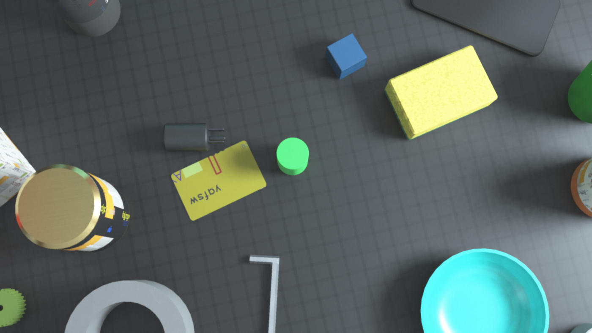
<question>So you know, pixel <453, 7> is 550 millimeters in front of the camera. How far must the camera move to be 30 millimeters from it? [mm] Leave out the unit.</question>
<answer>520</answer>
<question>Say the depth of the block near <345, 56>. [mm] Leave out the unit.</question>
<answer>524</answer>
